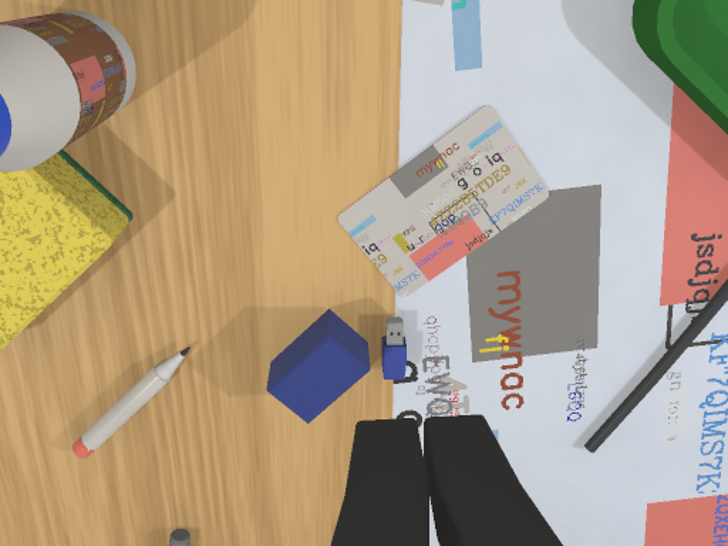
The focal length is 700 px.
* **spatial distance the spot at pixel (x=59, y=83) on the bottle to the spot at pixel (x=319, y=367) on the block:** 17 cm
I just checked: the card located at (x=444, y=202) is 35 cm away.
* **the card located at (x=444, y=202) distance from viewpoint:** 35 cm
